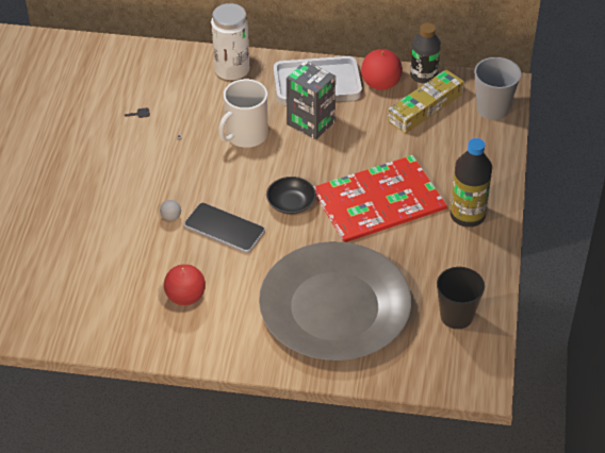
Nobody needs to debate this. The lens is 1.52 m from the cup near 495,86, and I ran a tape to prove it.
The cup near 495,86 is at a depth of 1.52 m.
